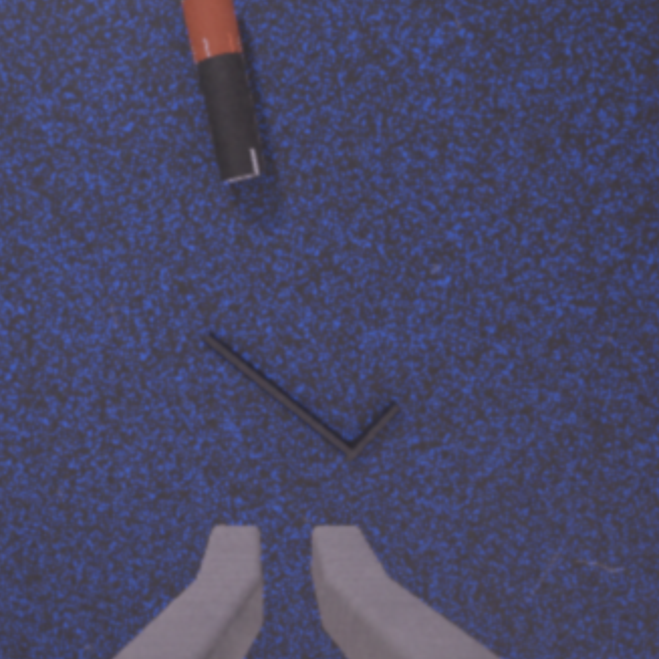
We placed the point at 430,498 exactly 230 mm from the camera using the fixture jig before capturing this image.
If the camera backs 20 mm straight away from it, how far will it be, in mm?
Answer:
Going by the figure you gave, it's 250 mm.
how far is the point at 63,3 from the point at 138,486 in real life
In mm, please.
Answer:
147 mm
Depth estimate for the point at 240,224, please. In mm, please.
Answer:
That's 207 mm.
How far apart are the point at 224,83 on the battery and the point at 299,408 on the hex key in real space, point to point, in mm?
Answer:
I get 97 mm.
